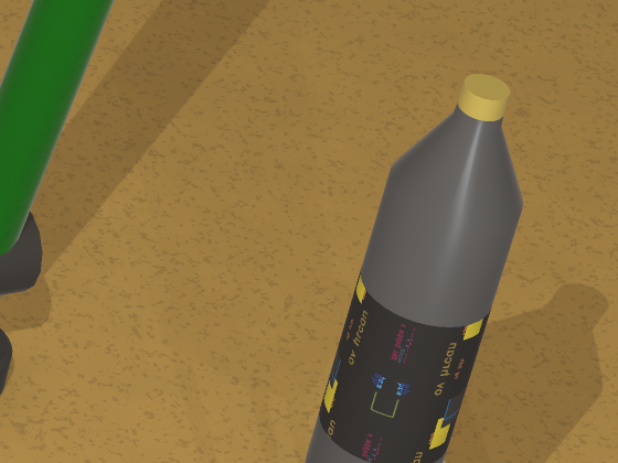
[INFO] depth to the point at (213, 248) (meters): 3.8
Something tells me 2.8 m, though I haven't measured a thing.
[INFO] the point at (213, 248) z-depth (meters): 3.8
